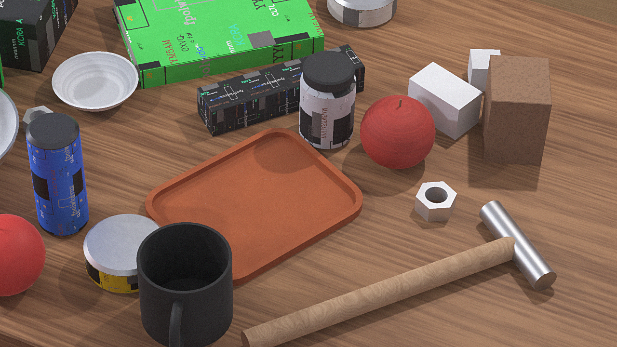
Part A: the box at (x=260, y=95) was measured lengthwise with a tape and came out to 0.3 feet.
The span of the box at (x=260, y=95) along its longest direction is 0.3 feet.
